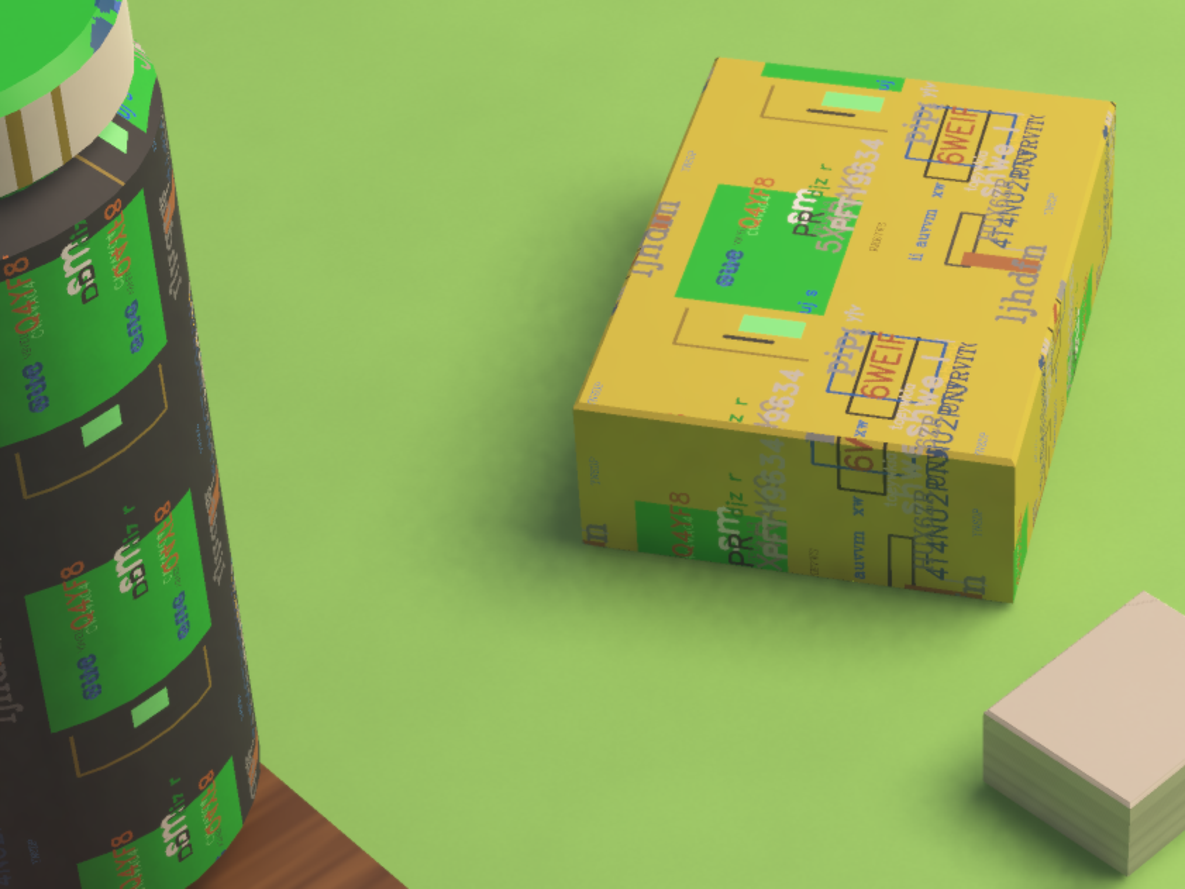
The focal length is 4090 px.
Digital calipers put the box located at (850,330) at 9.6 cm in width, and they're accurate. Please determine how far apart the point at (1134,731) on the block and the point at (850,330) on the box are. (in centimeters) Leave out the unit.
10.9
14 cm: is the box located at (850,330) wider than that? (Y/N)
N
